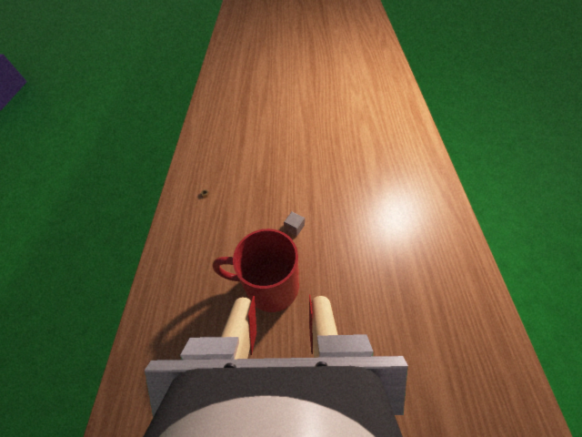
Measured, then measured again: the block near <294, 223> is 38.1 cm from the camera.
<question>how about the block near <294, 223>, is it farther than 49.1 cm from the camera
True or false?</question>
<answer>false</answer>
